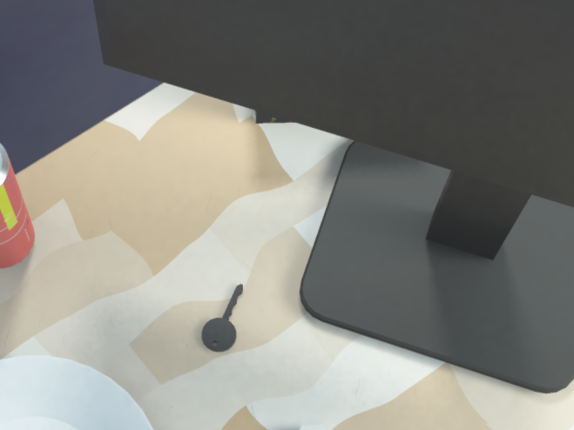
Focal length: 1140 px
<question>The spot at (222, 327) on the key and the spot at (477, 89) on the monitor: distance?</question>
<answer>29.8 centimetres</answer>
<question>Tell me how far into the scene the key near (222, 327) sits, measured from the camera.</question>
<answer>87.8 centimetres</answer>
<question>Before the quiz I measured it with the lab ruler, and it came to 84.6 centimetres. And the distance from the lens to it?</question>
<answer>84.6 centimetres</answer>
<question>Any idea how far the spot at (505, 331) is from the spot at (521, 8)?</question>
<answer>32.7 centimetres</answer>
